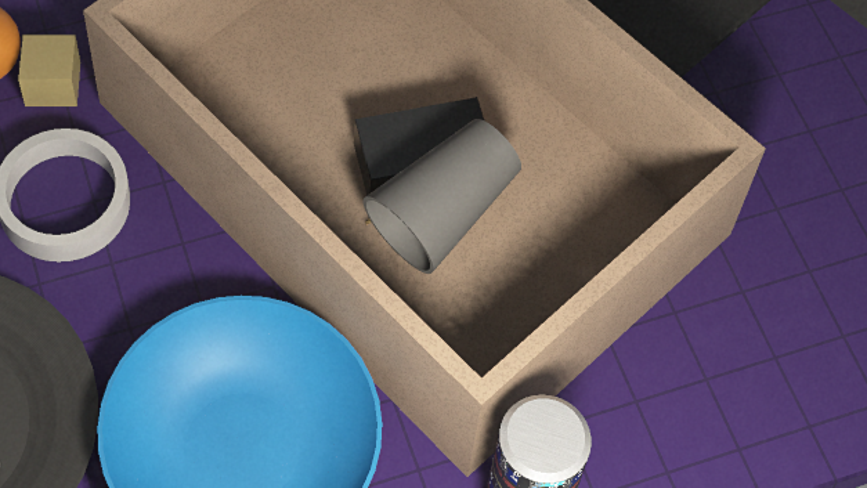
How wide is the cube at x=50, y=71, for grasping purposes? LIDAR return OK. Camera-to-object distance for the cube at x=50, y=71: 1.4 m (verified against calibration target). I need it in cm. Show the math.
Distance from the camera = 140.0 cm (given)
Edge pixels: (20, 70), (79, 70)
Apparent span = 79 - 20 = 59 px
Focal length ≈ 1830 px
True span = distance from the camera * apparent span / focal length = 140.0 * 59 / 1830 = 4.5 cm
